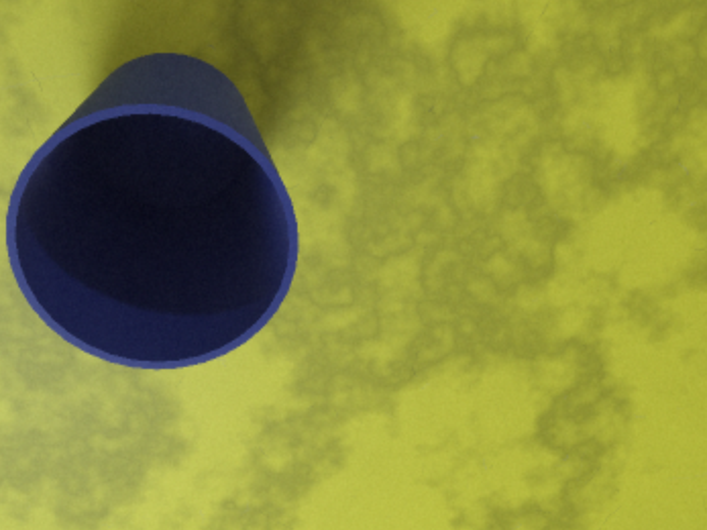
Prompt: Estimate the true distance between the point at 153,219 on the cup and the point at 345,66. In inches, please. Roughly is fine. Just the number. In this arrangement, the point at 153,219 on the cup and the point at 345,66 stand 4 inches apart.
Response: 4

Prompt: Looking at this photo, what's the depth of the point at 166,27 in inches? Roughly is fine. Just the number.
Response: 20

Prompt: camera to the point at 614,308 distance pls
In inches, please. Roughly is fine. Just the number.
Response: 22

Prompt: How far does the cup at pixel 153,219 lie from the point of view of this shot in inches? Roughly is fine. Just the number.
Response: 20

